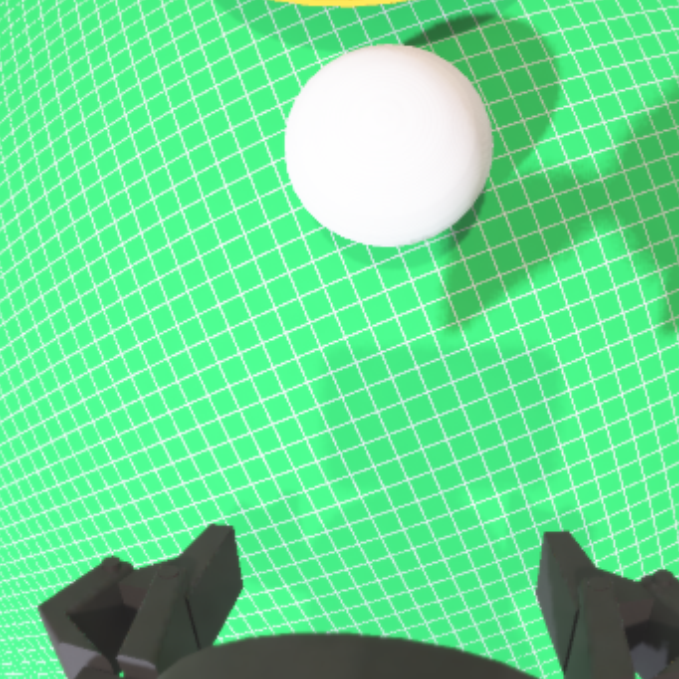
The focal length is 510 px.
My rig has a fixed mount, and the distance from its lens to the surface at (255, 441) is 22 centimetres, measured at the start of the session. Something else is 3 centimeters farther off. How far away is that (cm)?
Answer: 25 centimeters
